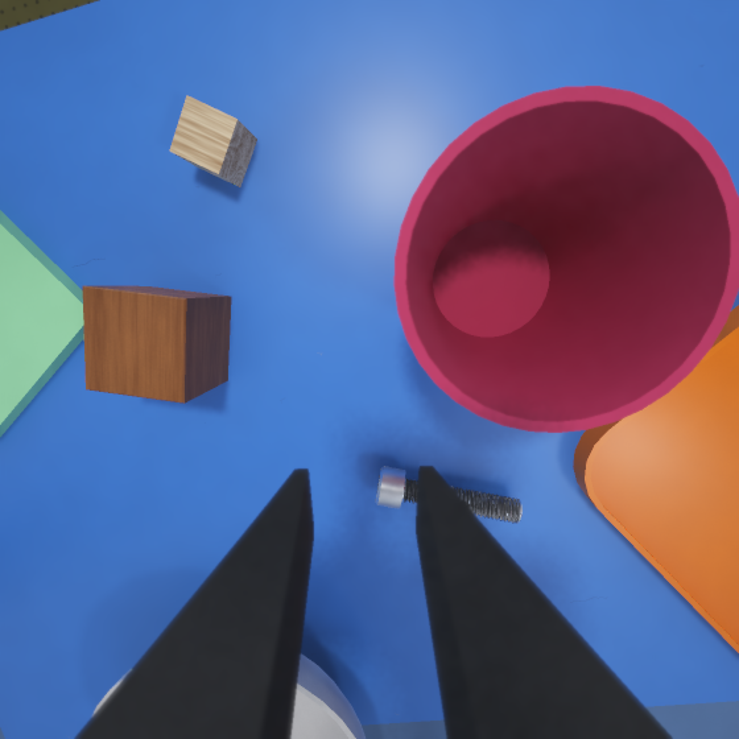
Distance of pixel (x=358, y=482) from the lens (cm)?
Approximately 20.7 centimetres.
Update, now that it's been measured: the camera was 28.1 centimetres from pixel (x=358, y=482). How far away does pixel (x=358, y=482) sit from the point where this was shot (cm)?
28.1 centimetres.
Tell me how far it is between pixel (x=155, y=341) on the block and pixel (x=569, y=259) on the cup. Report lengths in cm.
Approximately 22.4 centimetres.
